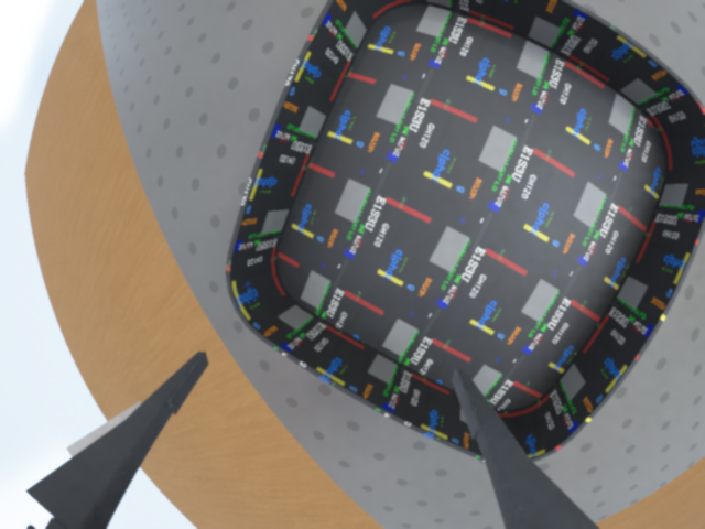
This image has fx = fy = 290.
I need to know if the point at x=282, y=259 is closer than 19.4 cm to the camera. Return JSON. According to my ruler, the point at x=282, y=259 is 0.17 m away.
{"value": true}
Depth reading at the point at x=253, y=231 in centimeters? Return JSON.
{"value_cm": 13.7}
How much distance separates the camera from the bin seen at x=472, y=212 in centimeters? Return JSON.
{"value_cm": 13}
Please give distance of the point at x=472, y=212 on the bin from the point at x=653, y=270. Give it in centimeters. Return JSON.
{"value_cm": 9.8}
